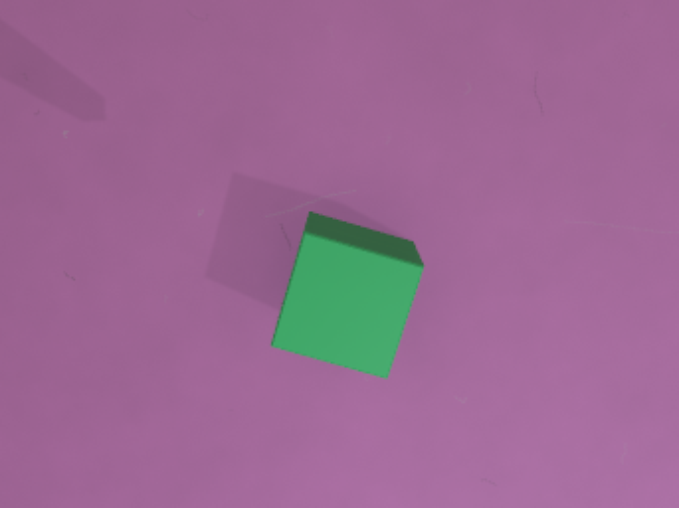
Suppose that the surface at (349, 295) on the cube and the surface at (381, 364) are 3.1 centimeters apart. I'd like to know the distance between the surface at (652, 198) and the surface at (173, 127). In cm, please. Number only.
21.2
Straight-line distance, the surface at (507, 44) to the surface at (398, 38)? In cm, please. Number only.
4.6
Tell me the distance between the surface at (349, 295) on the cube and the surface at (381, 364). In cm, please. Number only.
3.1
